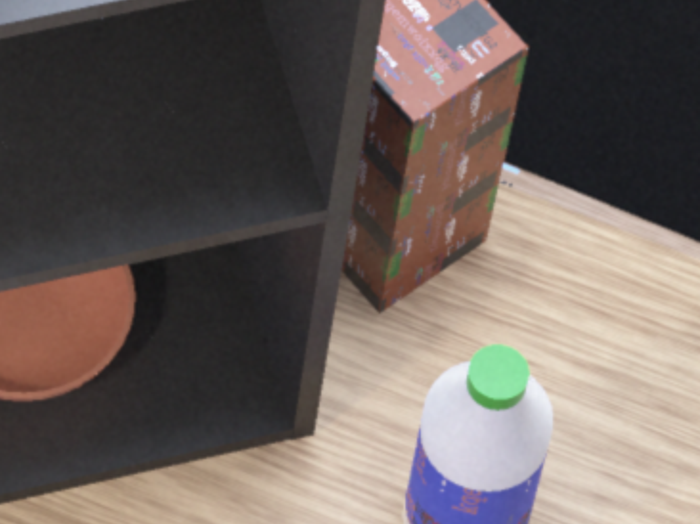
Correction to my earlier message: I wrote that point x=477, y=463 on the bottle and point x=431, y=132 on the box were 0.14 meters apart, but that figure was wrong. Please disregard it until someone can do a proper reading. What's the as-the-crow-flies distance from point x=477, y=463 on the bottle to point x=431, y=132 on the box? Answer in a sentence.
A straight line from point x=477, y=463 on the bottle to point x=431, y=132 on the box would be 0.17 meters long.
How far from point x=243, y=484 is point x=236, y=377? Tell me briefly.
Straight-line distance, point x=236, y=377 to point x=243, y=484: 0.06 meters.
